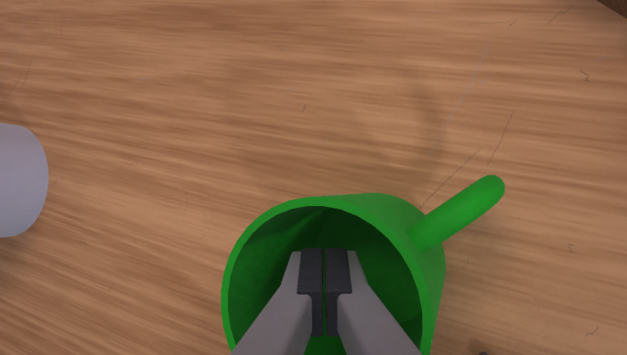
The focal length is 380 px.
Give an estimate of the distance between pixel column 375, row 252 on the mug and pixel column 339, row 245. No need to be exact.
2 cm
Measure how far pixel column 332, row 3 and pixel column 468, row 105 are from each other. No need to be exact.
10 cm
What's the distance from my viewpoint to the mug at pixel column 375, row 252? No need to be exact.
20 cm
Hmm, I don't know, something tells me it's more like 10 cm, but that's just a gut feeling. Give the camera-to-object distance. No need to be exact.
20 cm
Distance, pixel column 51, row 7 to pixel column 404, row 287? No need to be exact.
34 cm
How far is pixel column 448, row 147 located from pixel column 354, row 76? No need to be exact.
7 cm
